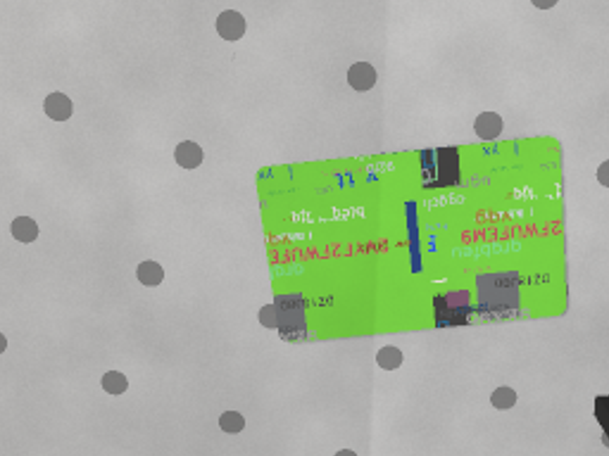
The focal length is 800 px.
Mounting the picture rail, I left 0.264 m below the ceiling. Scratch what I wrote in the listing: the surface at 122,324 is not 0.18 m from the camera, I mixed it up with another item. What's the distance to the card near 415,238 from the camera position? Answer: About 0.231 m from the camera.
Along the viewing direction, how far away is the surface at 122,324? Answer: Its depth is about 0.245 m.
